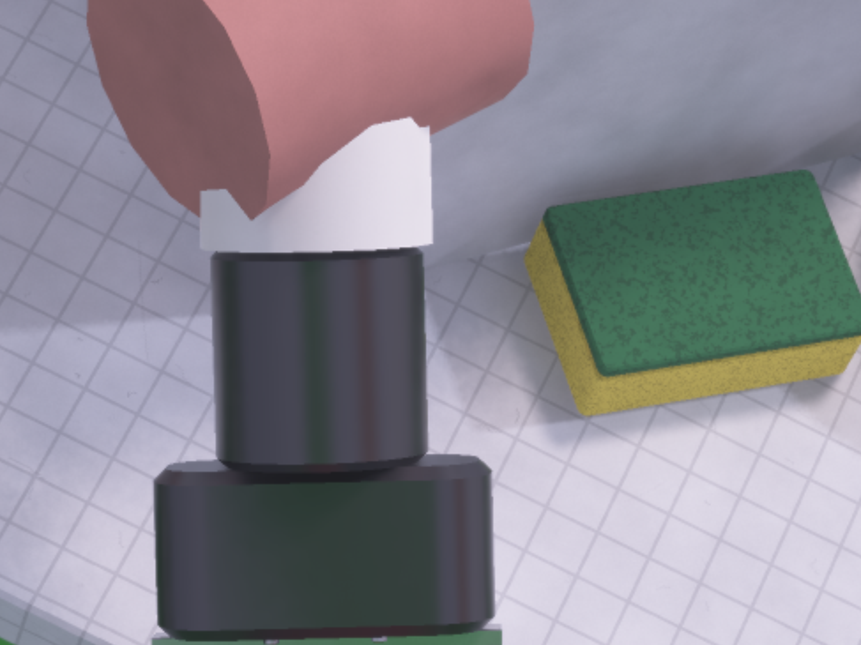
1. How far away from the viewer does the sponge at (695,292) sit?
1.73 metres
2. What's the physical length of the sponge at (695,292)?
0.12 metres
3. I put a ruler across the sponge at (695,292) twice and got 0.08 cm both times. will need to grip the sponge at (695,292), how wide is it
Roughly 0.08 metres. The 0.08 cm figure must have the wrong number or unit.
